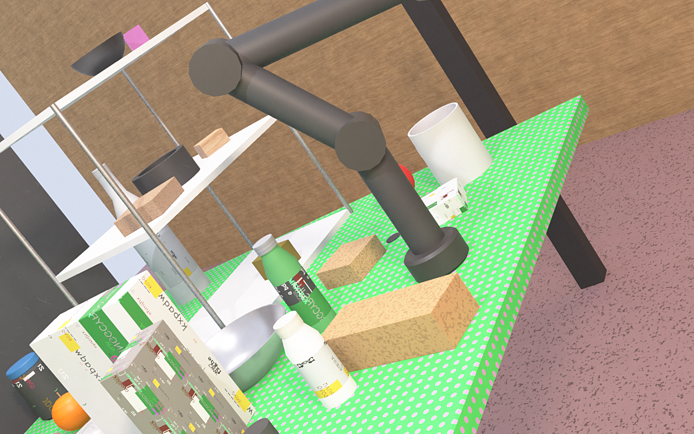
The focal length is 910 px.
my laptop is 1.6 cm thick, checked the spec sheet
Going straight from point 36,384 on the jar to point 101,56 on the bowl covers 60.9 cm.
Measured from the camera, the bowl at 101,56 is 133 cm away.
